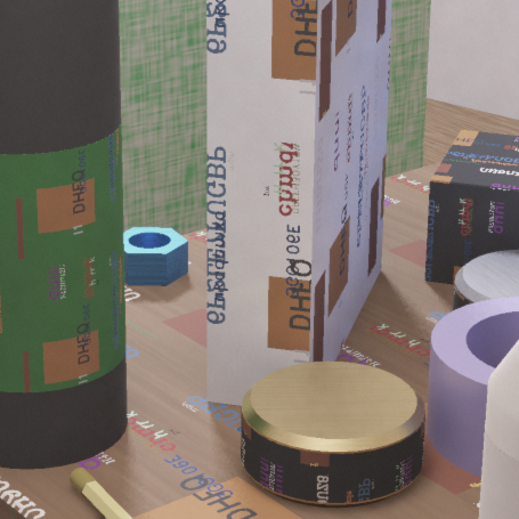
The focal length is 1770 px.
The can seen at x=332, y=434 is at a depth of 78 cm.
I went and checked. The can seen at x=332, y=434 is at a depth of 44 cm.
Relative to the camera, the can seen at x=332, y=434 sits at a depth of 44 cm.
